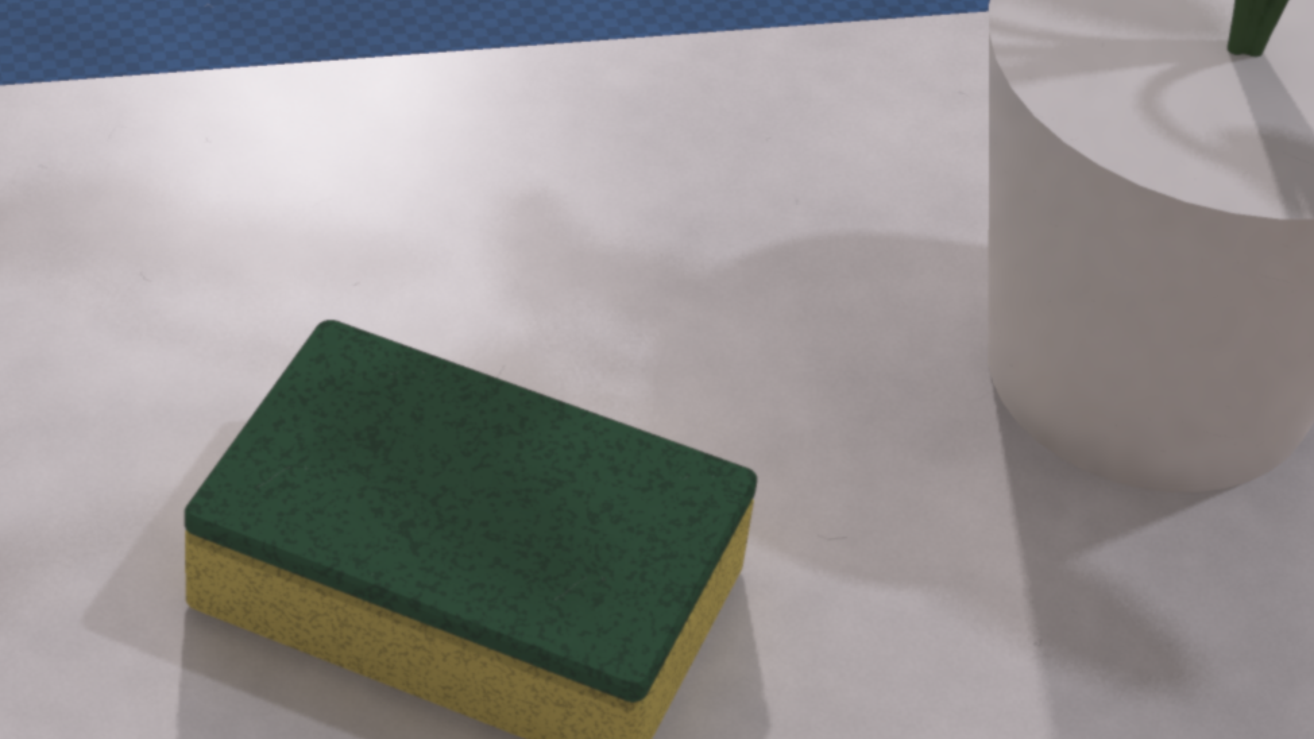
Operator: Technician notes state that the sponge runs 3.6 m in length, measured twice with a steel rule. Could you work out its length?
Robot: I think there's been a mix-up: it looks like 0.11 m, not 3.6 m.
